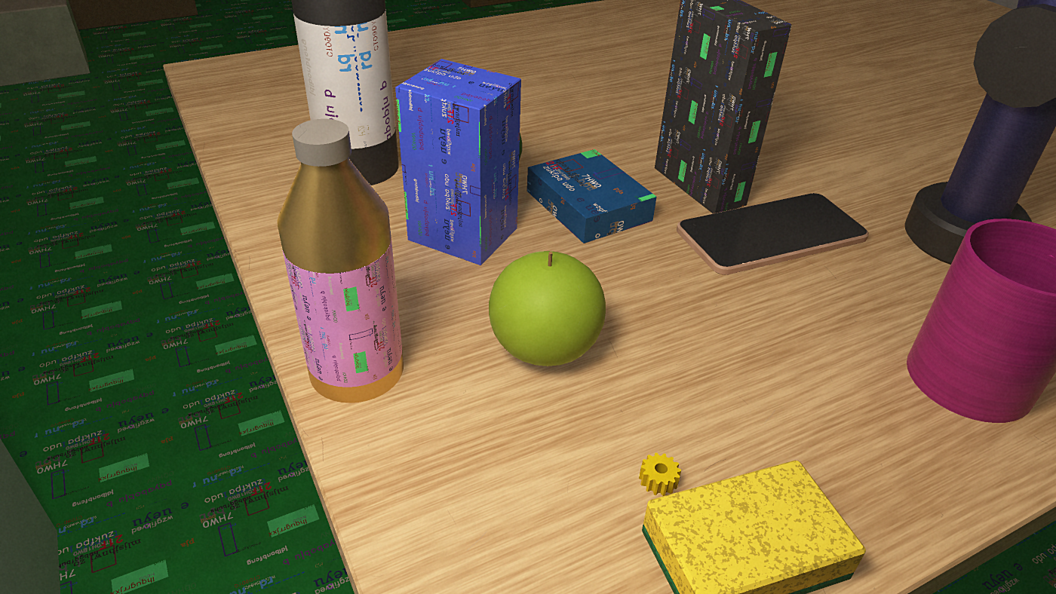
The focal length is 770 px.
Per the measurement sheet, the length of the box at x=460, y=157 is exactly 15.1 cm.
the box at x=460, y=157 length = 15.1 cm
